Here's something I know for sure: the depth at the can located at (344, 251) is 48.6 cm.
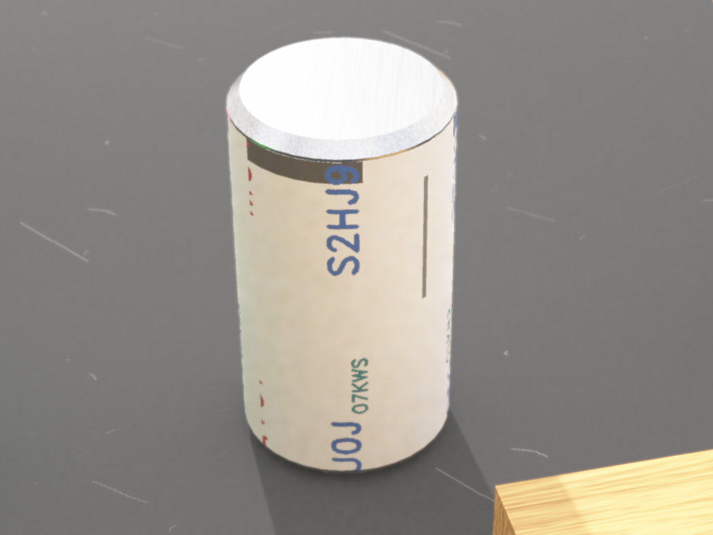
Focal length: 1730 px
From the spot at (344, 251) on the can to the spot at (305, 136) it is 3.6 cm.
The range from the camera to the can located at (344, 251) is 48.6 cm.
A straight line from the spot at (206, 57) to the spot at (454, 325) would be 22 cm long.
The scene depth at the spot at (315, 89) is 49.2 cm.
